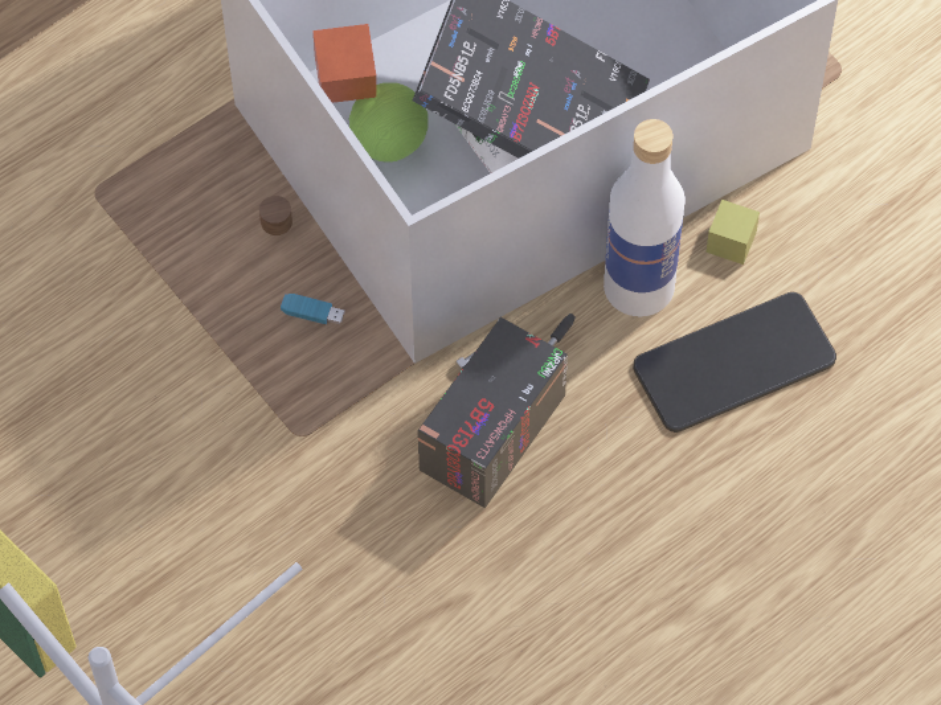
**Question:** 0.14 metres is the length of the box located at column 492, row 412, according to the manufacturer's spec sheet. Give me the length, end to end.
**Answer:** 0.14 metres

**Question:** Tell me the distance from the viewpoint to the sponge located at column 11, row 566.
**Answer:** around 2.14 metres

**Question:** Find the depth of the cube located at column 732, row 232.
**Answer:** around 2.5 metres

